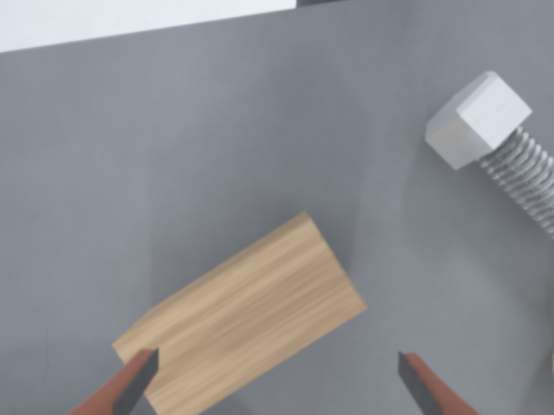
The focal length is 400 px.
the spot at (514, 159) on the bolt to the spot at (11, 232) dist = 0.2 metres
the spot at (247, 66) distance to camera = 0.167 metres
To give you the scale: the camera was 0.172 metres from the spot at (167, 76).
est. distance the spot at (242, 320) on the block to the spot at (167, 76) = 0.106 metres
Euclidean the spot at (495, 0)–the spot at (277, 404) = 0.197 metres
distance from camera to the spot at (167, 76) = 0.172 metres
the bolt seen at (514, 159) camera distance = 0.147 metres
